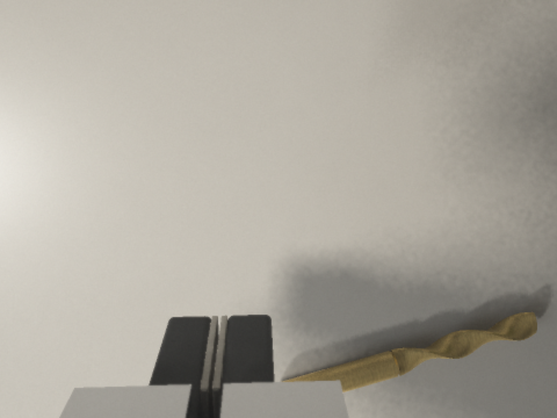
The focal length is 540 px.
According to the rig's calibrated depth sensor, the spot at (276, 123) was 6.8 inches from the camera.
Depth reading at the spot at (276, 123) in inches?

You said it's 6.8 inches.

